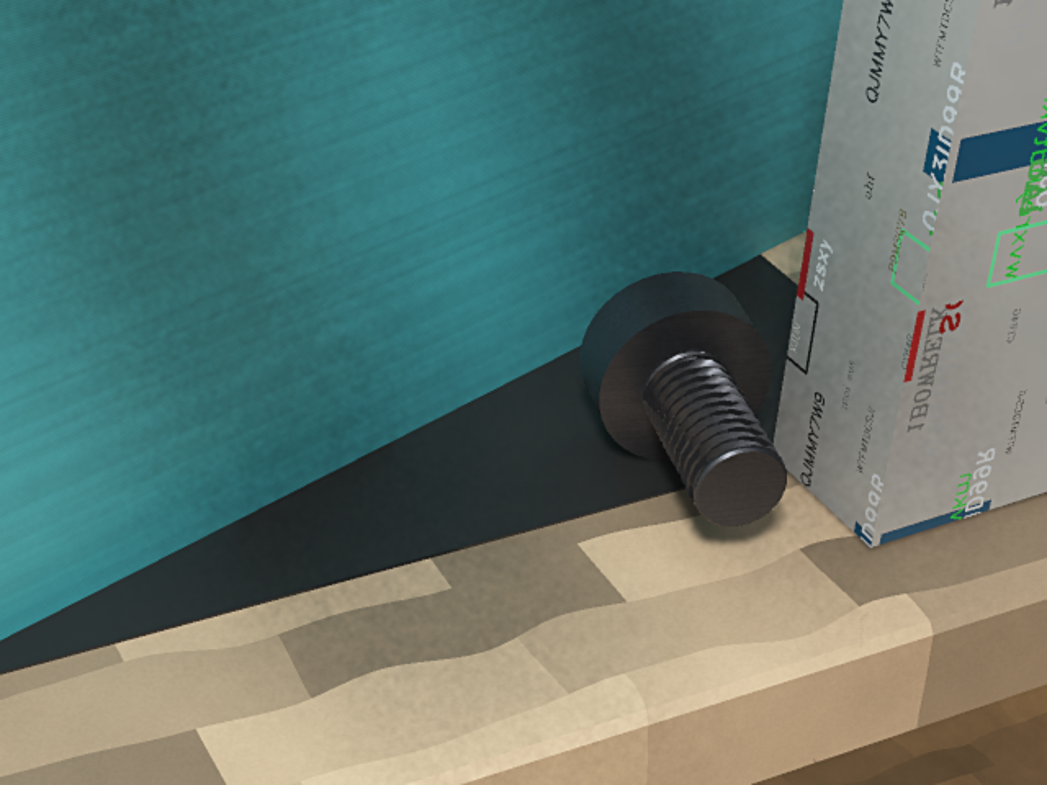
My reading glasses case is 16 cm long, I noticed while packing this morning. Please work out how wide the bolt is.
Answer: 3.6 cm
